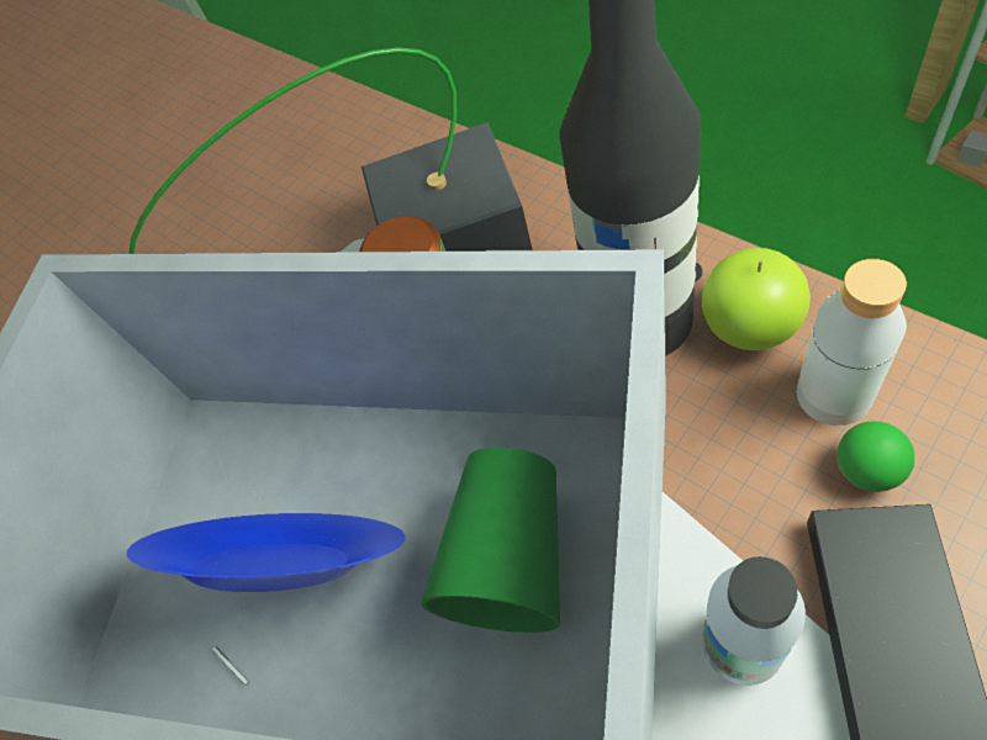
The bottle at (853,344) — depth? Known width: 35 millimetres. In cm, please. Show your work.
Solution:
Physical size = 3.5 cm (your figure)
Edges: (814, 324), (892, 359)
Size in pixels = sqrt((892 - 814)^2 + (359 - 324)^2) = 85 px
Focal length ≈ 790 px
Depth = focal length * physical size / size in pixels = 790 * 3.5 / 85 = 32.5 cm
